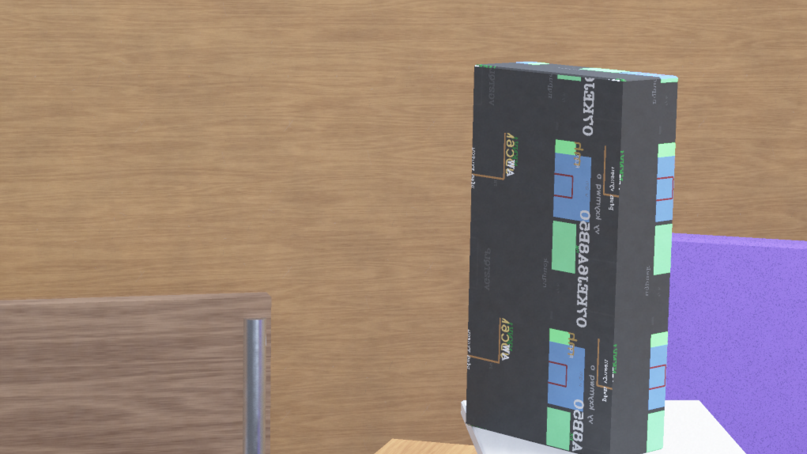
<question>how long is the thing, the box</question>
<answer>Approx. 17.4 centimetres.</answer>
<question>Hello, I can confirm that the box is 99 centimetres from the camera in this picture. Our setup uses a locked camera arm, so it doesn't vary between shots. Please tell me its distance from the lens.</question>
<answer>99 centimetres.</answer>
